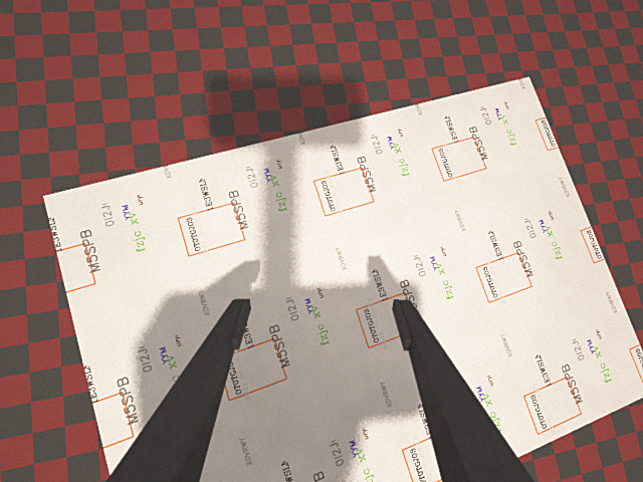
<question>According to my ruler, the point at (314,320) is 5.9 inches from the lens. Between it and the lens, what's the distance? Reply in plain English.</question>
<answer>It's 5.9 inches.</answer>
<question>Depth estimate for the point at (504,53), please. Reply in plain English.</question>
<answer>7.3 inches.</answer>
